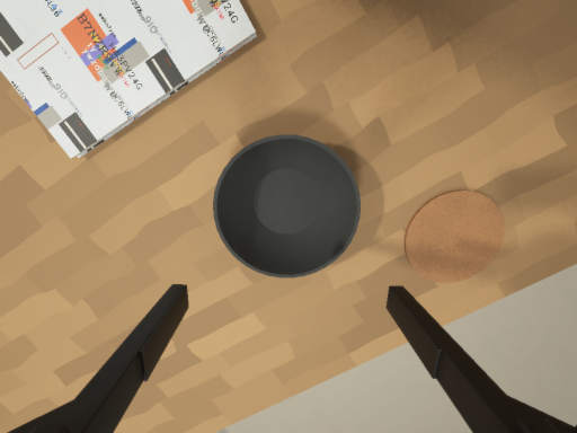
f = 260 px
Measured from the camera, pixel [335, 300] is 10.6 inches away.
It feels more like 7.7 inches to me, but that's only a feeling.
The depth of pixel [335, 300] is 10.6 inches.
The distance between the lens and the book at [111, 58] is 7.8 inches.
